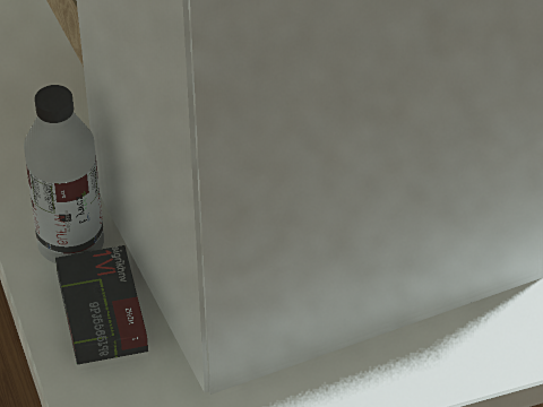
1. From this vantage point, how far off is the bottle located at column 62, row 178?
1.72 meters
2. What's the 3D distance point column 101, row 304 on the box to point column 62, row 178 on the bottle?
0.11 meters
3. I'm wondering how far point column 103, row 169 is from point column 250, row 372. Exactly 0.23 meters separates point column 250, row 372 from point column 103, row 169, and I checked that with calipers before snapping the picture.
0.23 meters
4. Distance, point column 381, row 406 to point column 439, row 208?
0.17 meters
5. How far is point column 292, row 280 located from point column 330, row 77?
0.21 meters
